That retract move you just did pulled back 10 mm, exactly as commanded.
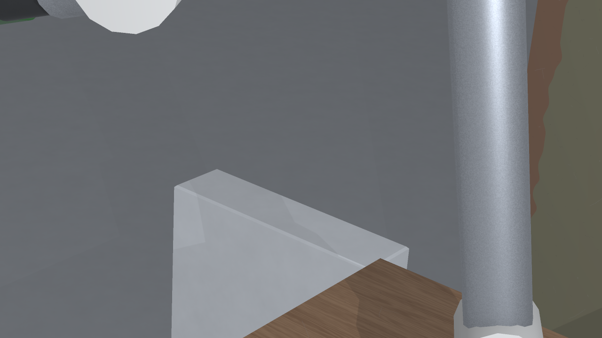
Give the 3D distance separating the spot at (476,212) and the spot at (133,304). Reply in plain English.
approx 1808 mm
